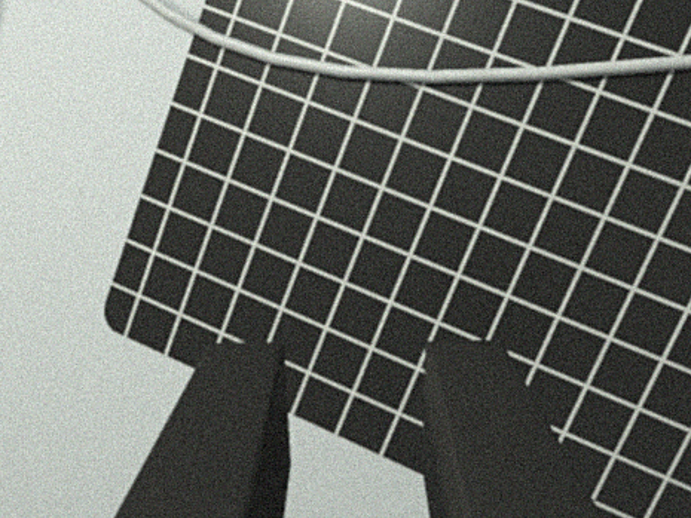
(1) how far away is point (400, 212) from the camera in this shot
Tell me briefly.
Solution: Close to 29 cm.
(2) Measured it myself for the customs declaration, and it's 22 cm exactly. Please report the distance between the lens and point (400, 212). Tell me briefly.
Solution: I'll go with the given 22 cm.
